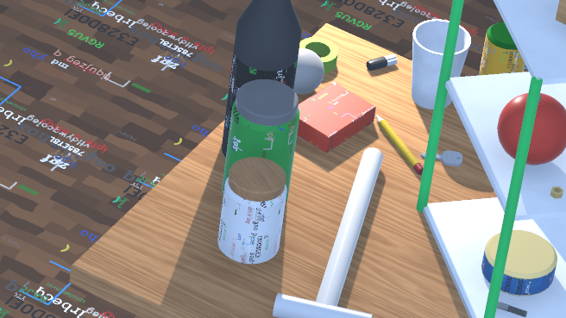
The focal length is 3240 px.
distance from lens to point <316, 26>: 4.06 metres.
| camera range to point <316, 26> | 4.06 metres |
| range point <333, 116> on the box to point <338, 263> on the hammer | 0.2 metres |
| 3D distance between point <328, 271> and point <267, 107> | 0.15 metres |
